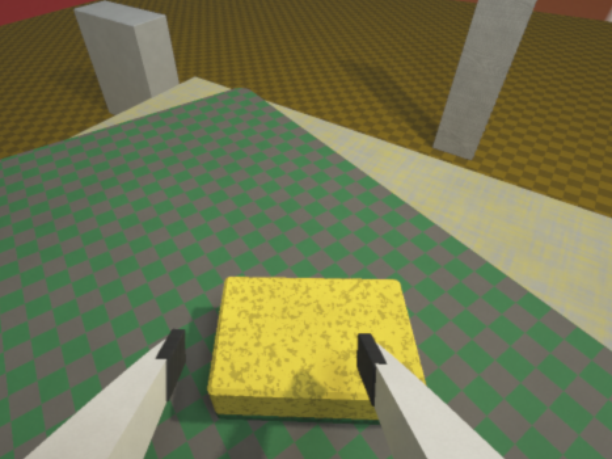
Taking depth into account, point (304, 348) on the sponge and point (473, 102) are 1838mm apart.
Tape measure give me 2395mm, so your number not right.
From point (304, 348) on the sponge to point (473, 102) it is 2395mm.
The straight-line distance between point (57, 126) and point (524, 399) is 3276mm.
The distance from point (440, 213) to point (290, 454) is 254mm.
